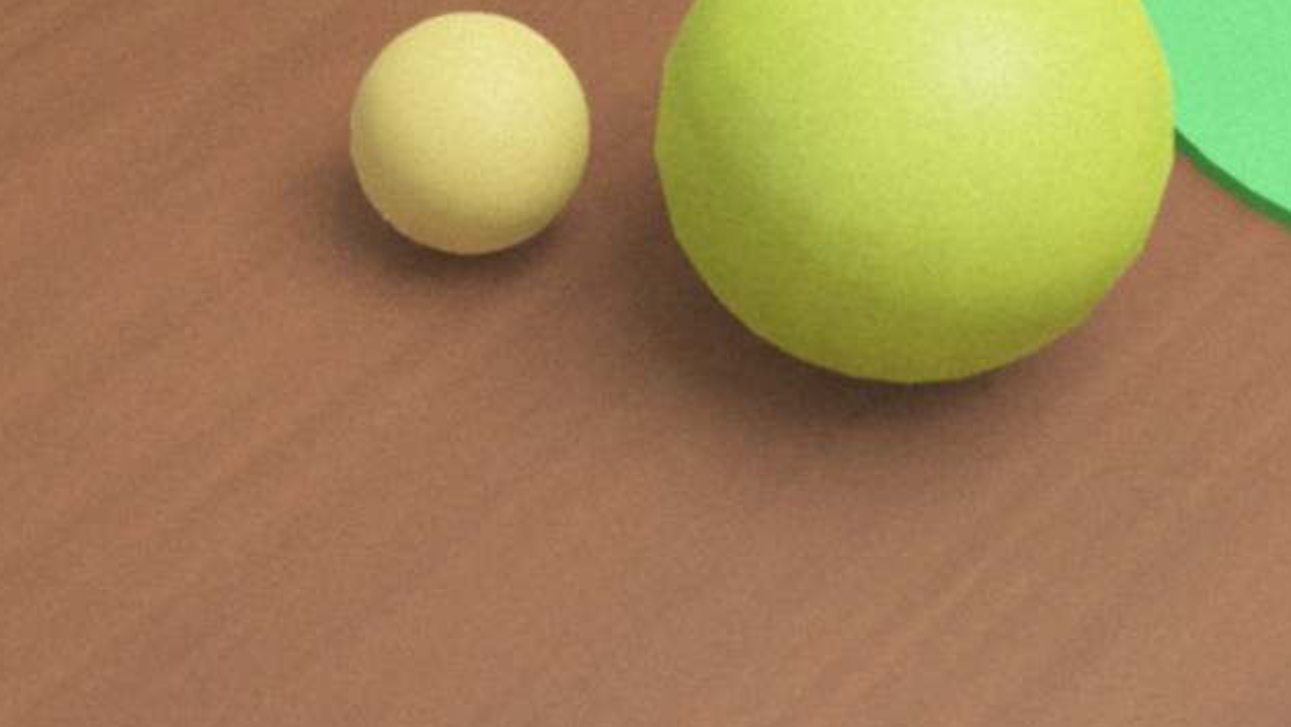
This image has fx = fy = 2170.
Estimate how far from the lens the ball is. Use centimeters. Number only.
34.3
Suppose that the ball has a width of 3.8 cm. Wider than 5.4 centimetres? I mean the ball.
No
